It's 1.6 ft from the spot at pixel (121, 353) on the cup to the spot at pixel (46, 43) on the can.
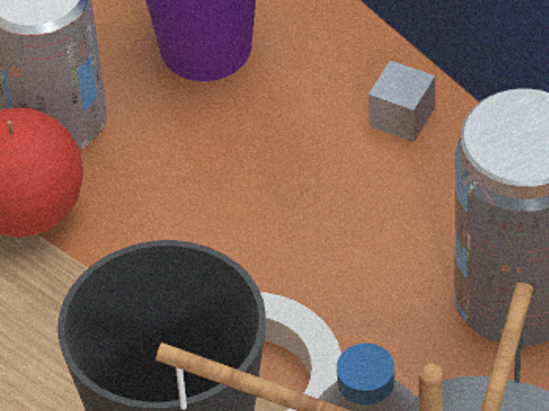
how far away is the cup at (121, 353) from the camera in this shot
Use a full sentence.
The distance from the camera to the cup at (121, 353) is 4.1 ft.
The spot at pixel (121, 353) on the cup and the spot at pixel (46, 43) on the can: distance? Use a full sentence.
Between the spot at pixel (121, 353) on the cup and the spot at pixel (46, 43) on the can, the distance is 1.6 ft.
